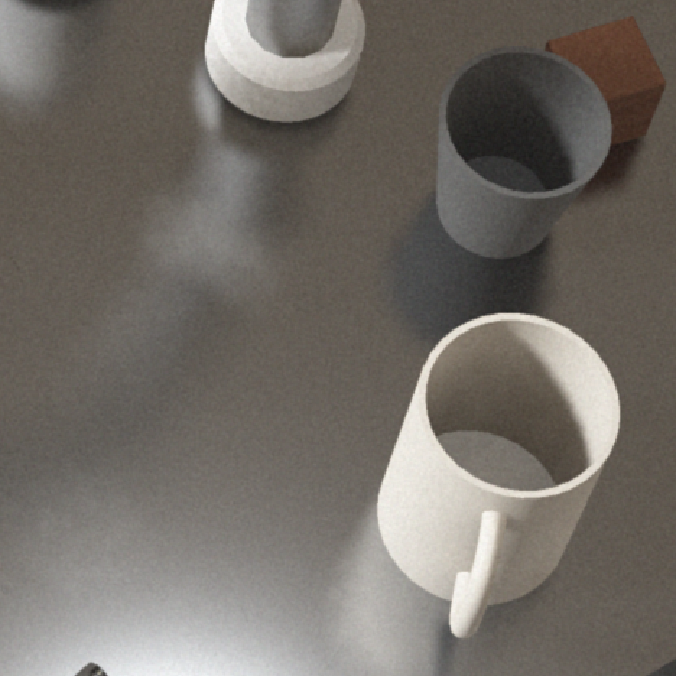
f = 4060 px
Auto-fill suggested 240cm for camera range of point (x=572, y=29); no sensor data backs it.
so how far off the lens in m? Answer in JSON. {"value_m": 1.83}
